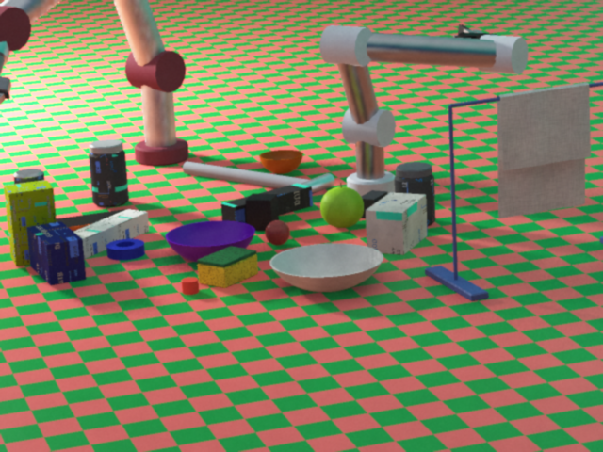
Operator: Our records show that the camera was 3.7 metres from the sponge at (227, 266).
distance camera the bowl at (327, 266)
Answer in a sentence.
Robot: The depth is 3.77 metres.
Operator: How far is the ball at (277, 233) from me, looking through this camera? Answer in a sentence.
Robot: That's 3.95 metres.
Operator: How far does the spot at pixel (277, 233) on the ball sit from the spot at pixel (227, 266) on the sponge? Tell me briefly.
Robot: Straight line: 0.27 metres.
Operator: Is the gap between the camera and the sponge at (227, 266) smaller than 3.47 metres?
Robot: No
